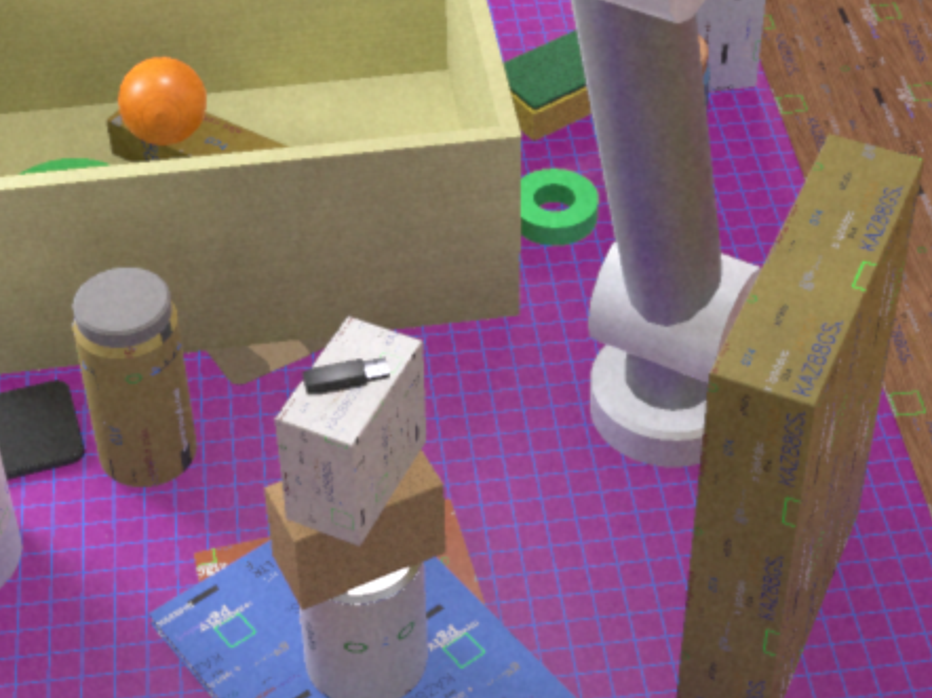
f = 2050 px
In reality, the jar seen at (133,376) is 64 mm wide.
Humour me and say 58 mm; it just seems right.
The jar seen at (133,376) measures 64 mm across.
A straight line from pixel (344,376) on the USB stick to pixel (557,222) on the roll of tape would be 496 mm long.
